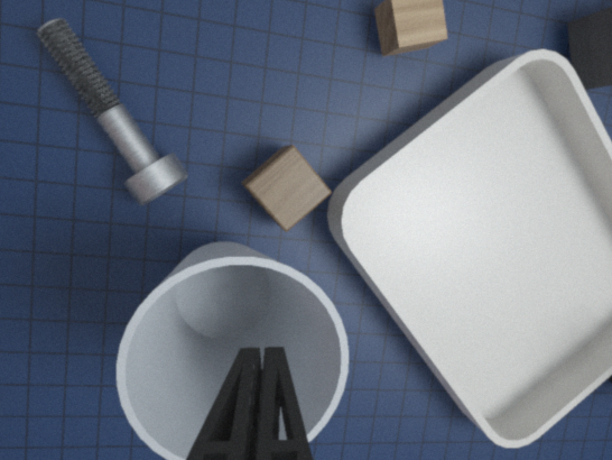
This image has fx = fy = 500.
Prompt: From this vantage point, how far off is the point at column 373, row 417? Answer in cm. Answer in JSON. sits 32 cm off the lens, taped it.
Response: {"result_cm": 32}

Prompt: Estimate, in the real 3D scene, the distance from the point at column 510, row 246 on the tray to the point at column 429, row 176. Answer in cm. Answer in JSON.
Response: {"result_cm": 7.3}

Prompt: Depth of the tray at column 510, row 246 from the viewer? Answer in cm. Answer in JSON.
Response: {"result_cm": 32}

